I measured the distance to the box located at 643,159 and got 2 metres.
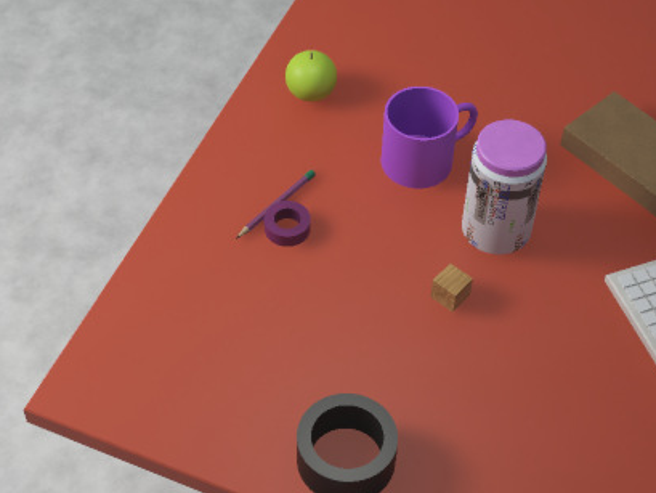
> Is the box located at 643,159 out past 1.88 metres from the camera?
Yes
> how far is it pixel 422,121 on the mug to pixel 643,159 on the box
0.33 metres
